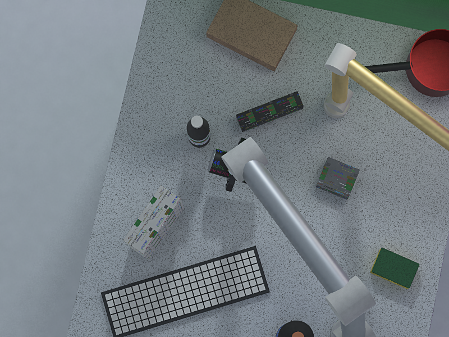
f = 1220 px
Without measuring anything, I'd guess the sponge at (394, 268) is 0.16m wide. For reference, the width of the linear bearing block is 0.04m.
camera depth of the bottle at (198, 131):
3.17m
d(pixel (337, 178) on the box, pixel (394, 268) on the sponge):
0.28m
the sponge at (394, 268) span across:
0.07m
